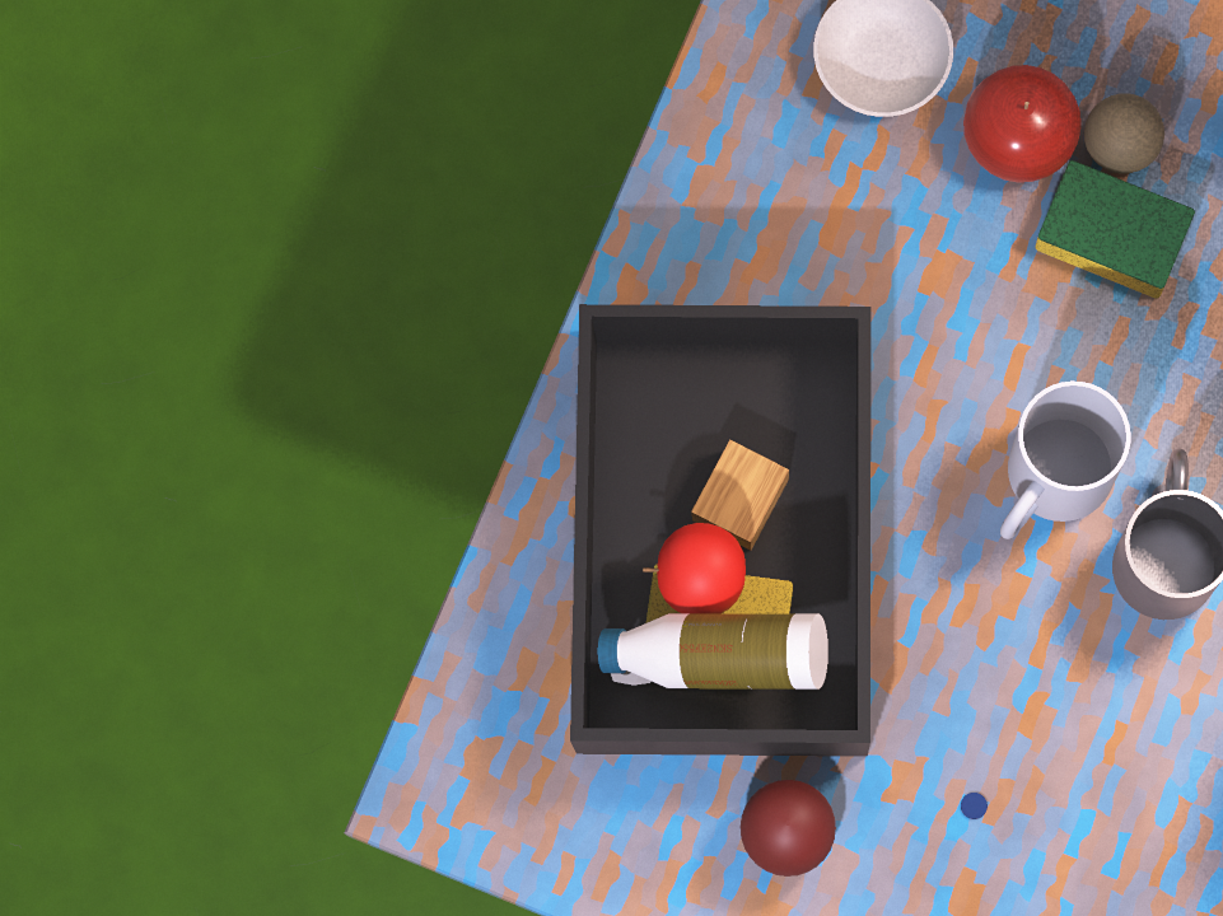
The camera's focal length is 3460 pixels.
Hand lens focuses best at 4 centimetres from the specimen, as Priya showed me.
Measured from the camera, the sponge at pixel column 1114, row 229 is 242 centimetres away.
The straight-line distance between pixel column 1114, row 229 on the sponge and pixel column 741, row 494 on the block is 32 centimetres.
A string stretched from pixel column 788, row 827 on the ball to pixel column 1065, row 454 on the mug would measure 33 centimetres.
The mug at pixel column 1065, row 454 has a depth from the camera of 242 centimetres.
